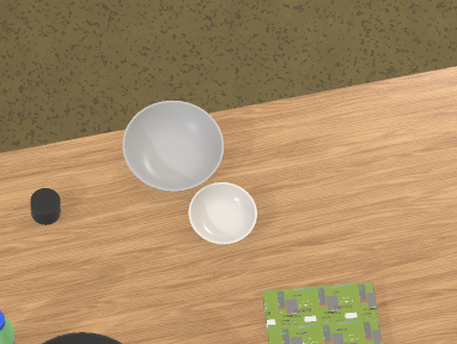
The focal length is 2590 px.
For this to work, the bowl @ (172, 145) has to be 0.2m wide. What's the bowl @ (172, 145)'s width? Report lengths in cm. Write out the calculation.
Depth: about 384.3 cm
Edges: (122, 146), (223, 146)
Size in pixels = 223 - 122 = 101 px
True size = depth * size in pixels / focal length = 384.3 * 101 / 2590 = 15.0 cm
